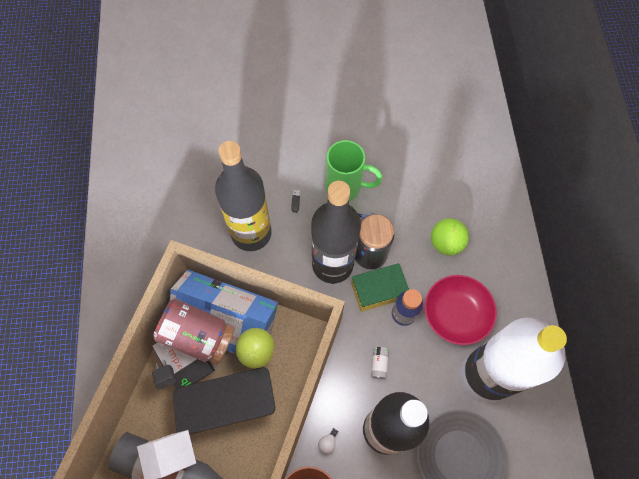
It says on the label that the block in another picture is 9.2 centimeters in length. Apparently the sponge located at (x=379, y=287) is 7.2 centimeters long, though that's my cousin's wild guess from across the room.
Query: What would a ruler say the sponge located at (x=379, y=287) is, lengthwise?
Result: approx. 9.2 centimeters
